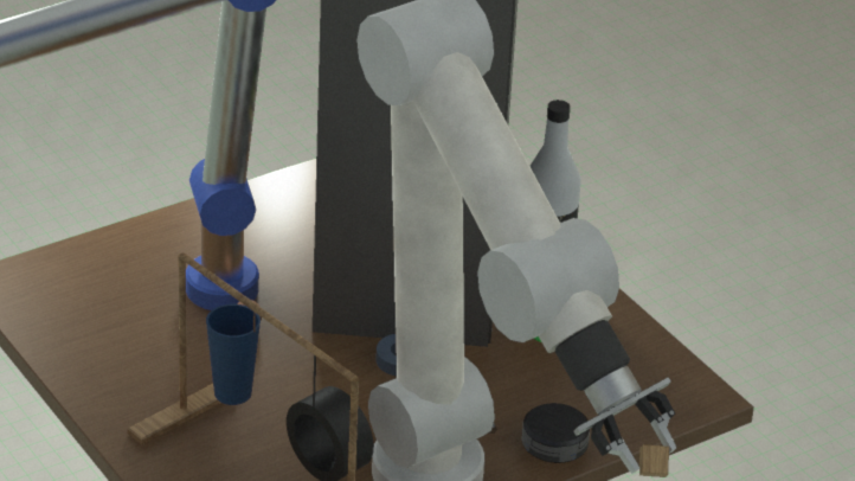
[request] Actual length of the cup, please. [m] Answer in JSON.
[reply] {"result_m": 0.12}
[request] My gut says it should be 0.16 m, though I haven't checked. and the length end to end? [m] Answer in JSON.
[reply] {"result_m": 0.12}
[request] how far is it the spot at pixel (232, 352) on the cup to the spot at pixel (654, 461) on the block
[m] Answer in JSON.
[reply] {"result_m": 0.59}
